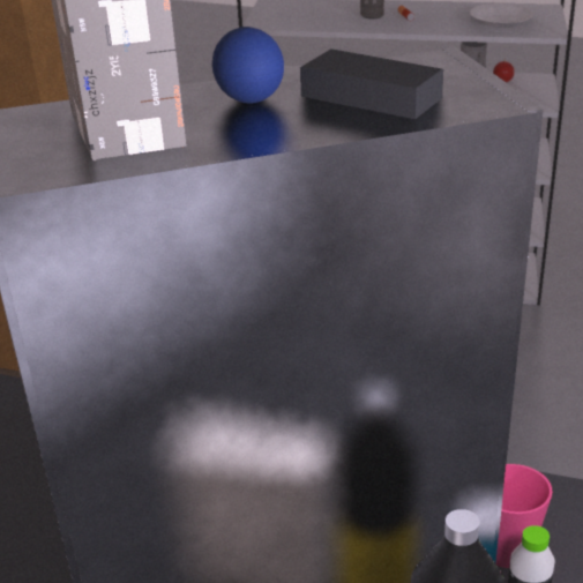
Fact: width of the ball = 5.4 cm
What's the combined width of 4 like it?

21.6 cm

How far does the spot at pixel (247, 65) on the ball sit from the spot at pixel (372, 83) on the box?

9.6 cm

